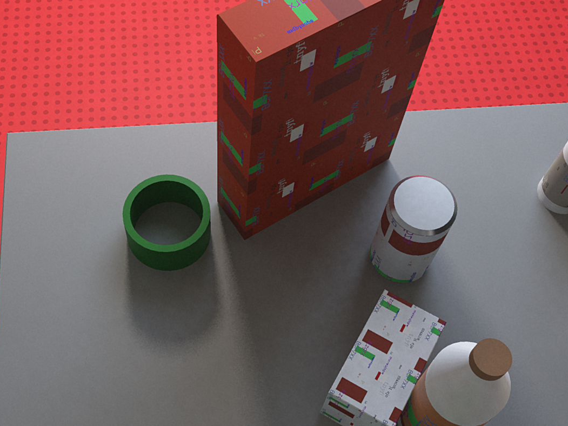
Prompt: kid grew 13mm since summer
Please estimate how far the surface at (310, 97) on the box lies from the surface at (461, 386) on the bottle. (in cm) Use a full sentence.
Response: Going straight from the surface at (310, 97) on the box to the surface at (461, 386) on the bottle covers 27.3 cm.

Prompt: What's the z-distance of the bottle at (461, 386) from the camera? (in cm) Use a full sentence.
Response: Measured from the camera, the bottle at (461, 386) is 66.2 cm away.

